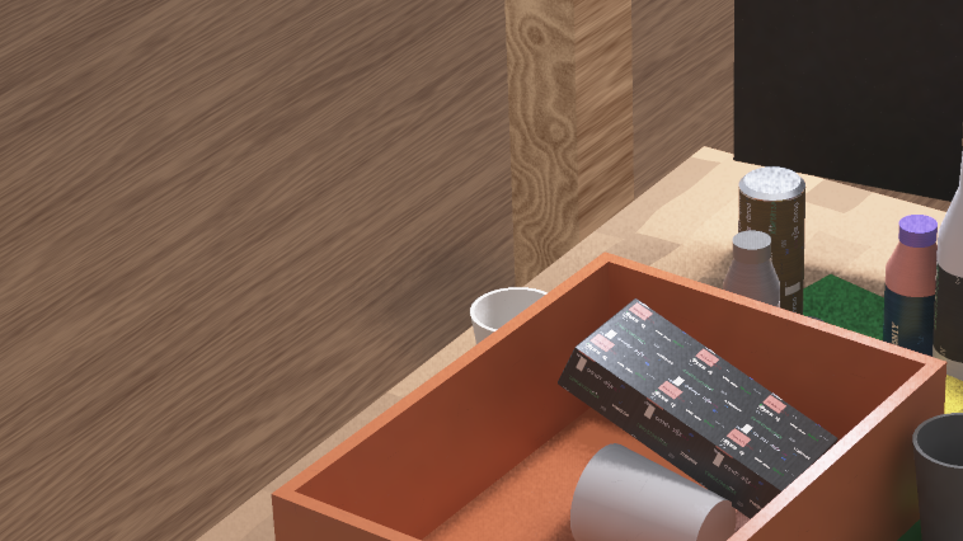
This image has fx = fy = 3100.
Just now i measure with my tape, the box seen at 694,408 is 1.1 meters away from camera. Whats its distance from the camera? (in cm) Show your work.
Distance from the camera ≈ 110.0 cm (given)
So the depth is 110.0 cm.
